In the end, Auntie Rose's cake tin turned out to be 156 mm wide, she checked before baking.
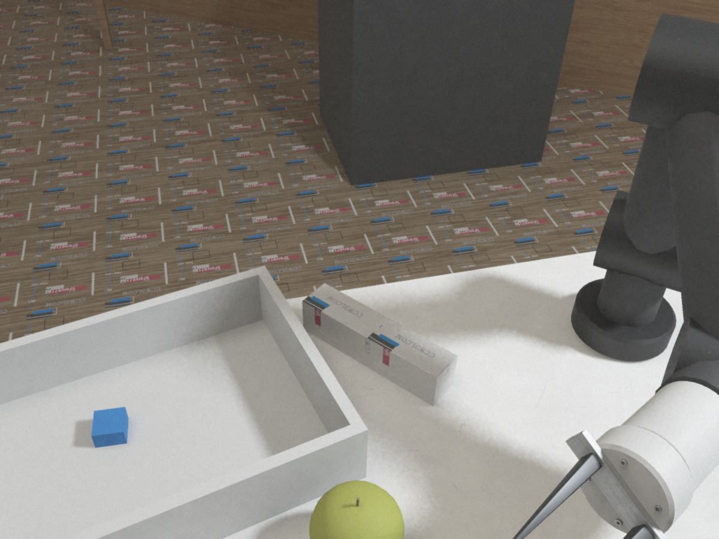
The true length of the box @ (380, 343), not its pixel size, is 193 mm.
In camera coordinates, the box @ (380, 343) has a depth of 786 mm.
